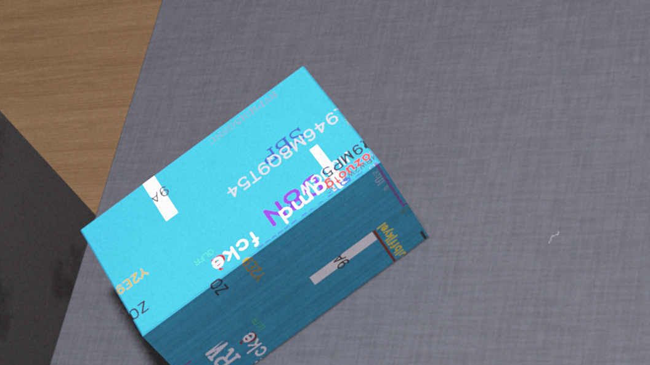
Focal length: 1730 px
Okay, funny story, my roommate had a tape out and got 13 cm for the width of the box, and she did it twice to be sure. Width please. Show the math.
True size ≈ 13.0 cm (as stated)
Answer: 13.0 cm
